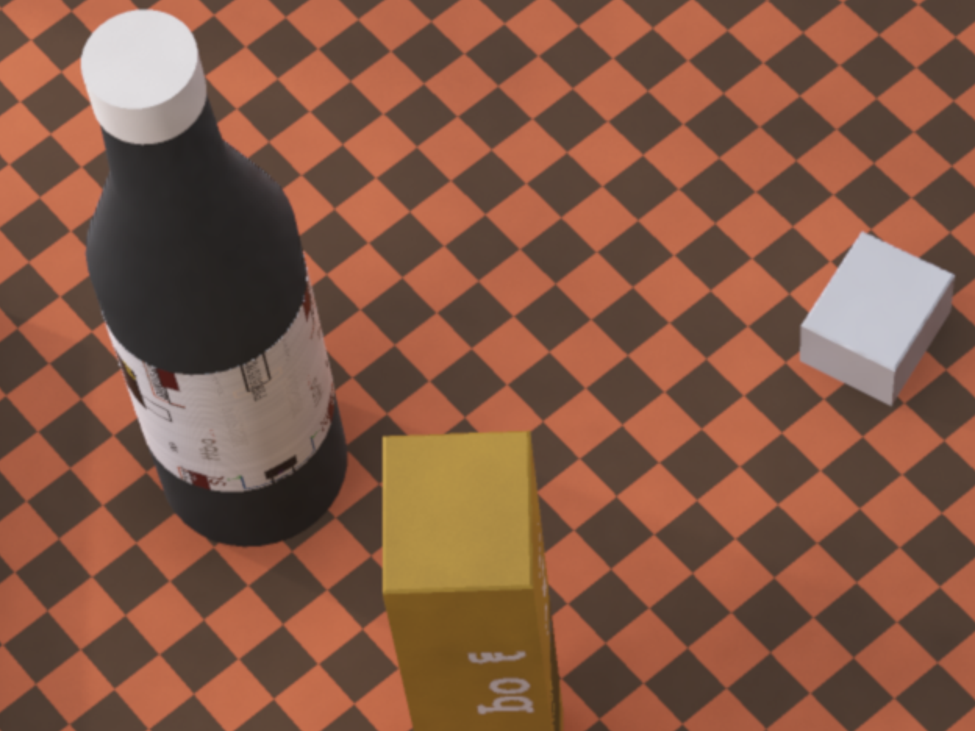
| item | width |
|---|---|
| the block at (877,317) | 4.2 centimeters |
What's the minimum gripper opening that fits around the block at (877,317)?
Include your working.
Real size ≈ 4.2 cm (as stated)
So the width is 4.2 cm.
